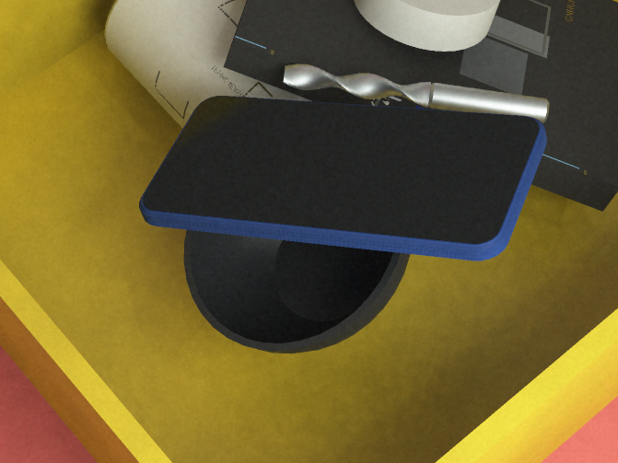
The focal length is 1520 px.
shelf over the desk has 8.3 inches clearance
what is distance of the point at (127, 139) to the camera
27.9 inches

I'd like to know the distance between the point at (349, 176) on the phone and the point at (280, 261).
3.2 inches

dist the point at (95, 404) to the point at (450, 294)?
8 inches

